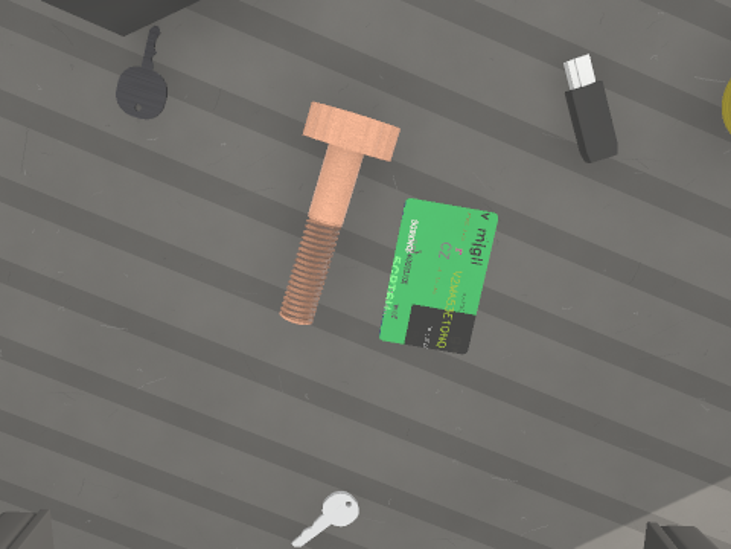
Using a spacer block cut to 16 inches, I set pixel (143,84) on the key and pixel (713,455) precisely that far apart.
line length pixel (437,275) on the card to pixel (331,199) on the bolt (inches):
3.3
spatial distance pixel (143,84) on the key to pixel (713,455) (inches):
16
